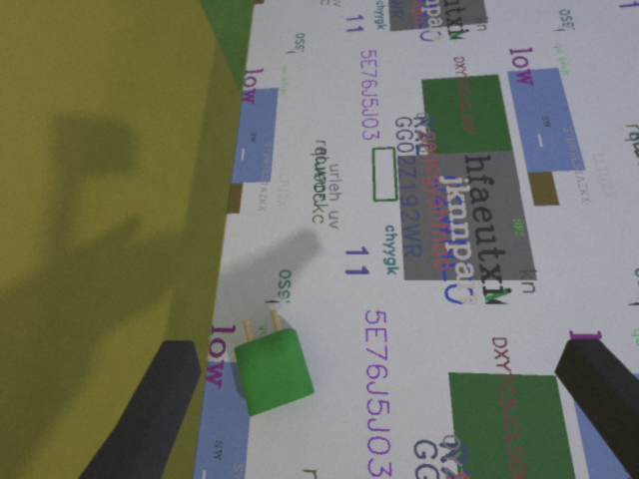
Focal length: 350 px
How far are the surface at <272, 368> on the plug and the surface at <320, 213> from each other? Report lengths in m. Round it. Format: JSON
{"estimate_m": 0.12}

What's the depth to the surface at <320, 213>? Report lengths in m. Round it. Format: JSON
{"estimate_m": 0.26}

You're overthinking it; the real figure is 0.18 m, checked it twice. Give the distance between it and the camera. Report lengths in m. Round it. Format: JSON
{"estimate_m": 0.18}

